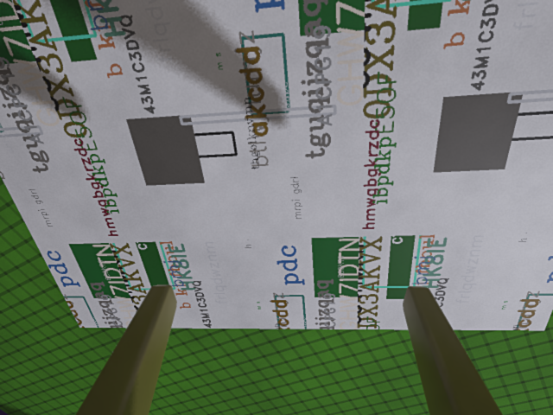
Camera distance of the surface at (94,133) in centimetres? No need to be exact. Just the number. 18
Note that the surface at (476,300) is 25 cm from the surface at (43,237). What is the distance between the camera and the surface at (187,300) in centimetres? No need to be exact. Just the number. 22
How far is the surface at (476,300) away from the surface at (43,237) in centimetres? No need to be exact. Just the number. 25
